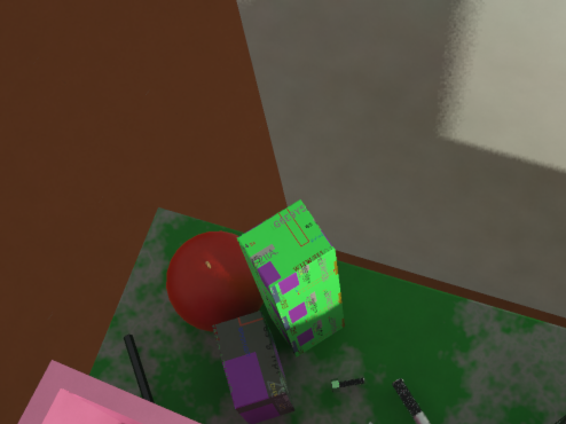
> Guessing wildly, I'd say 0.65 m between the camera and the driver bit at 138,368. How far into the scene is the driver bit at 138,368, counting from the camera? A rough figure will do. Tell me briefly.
Looks like 0.72 m.
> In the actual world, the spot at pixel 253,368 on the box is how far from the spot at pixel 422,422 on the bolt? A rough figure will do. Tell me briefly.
Estimated: 0.14 m.
